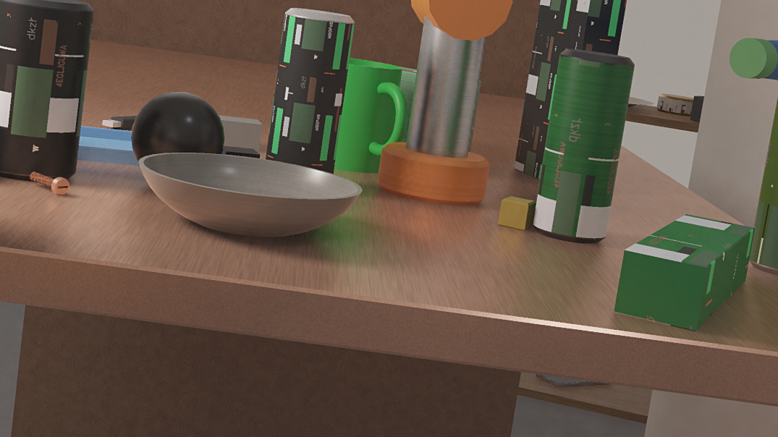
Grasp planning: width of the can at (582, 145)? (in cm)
about 5.2 cm
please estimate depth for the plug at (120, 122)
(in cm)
about 121.9 cm
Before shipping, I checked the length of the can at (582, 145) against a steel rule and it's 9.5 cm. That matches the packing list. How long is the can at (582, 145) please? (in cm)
9.5 cm
